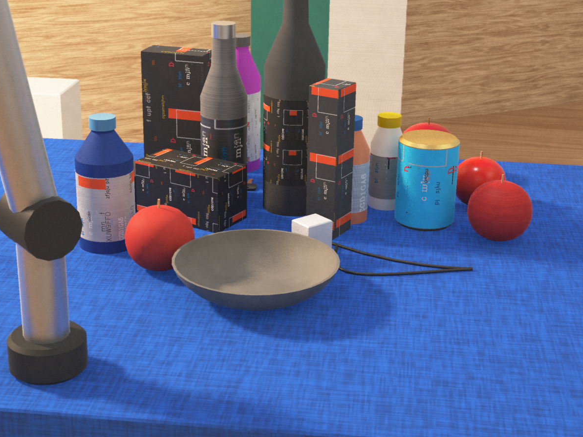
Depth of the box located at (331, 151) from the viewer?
Roughly 48.8 in.

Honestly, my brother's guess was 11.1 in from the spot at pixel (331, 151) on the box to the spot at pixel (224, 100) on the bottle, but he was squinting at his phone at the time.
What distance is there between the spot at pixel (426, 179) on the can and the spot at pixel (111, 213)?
Roughly 14.8 in.

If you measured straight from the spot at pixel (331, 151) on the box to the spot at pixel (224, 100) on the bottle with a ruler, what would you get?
Roughly 6.8 in.

